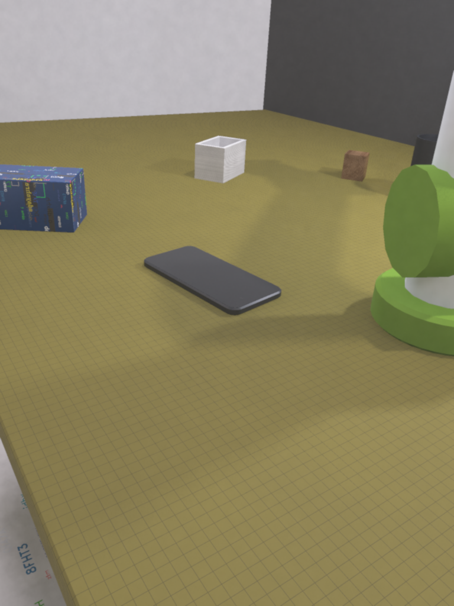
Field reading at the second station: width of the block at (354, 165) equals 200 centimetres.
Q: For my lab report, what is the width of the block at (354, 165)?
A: Roughly 4.2 centimetres. The 200 centimetres figure must have the wrong number or unit.
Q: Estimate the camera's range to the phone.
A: approximately 55 centimetres
